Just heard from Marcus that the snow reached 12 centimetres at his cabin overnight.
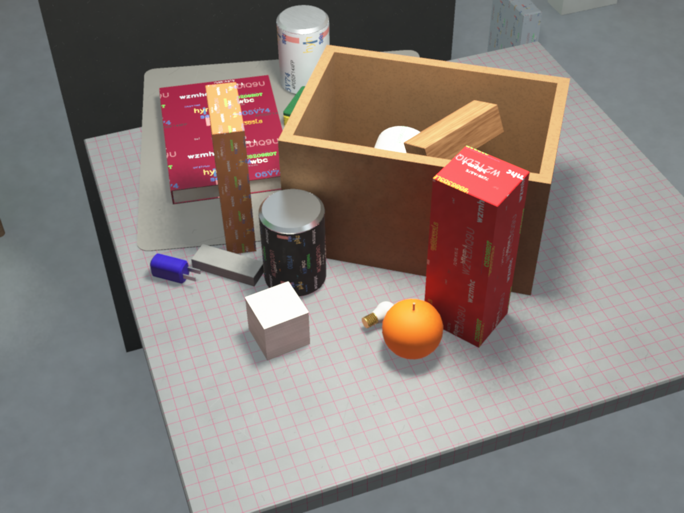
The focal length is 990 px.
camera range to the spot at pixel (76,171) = 260 centimetres
